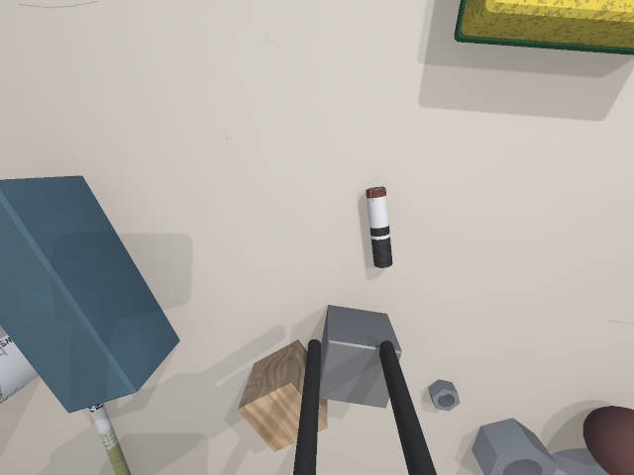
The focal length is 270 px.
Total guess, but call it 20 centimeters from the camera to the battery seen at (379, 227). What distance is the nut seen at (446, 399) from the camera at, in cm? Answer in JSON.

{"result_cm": 18}

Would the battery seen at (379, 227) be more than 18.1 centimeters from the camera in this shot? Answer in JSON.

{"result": false}

